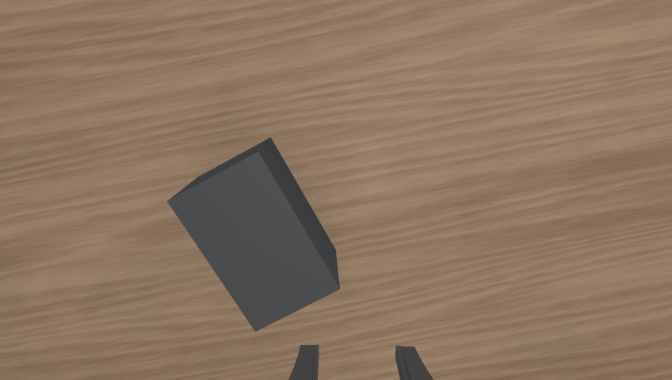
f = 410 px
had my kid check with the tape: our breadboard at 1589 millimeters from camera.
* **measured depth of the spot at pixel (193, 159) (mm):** 193
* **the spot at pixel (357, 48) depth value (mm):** 184
